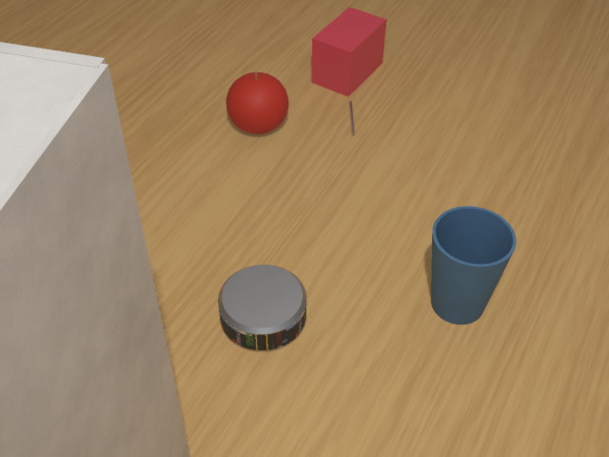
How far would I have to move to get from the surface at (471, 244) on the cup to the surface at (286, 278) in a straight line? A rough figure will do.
18 cm

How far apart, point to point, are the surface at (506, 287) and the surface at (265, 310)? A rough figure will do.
25 cm

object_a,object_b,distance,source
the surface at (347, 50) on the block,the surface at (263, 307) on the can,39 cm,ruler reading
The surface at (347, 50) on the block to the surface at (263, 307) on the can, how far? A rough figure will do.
39 cm

